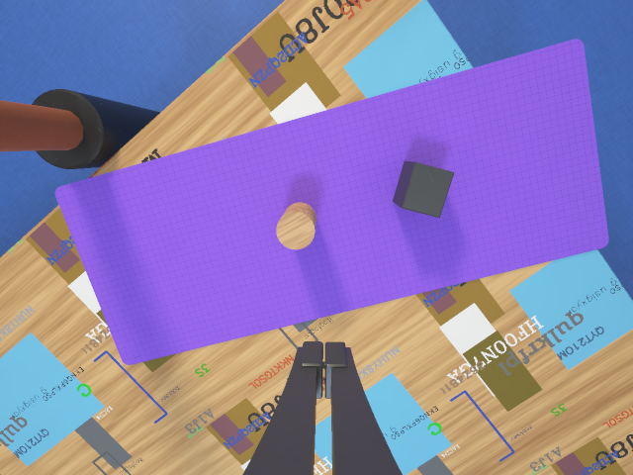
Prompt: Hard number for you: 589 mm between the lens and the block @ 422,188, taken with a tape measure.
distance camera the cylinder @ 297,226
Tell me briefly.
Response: 582 mm.

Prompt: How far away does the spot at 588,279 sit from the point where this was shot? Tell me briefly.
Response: It's 704 mm away.

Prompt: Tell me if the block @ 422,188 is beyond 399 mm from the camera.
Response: yes

